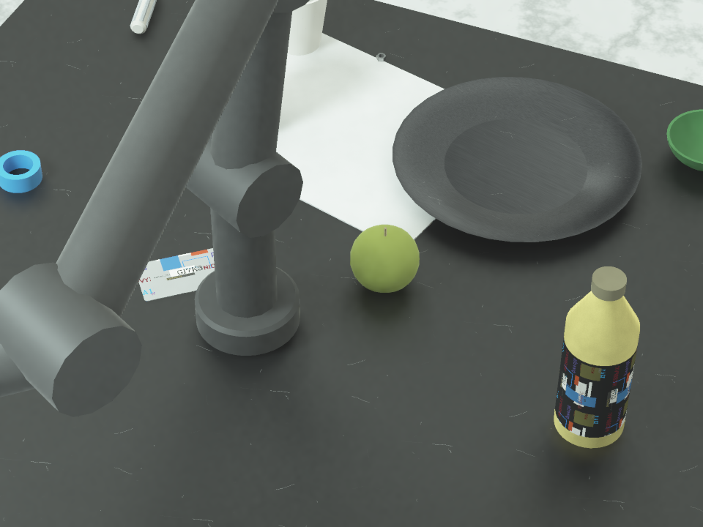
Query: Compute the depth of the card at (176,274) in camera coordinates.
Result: 1.86 meters
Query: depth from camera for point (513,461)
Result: 1.69 meters
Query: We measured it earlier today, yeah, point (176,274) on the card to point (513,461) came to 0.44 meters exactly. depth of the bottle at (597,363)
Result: 1.76 meters
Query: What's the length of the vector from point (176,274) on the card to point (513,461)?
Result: 0.44 meters
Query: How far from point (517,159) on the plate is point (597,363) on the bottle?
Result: 0.45 meters
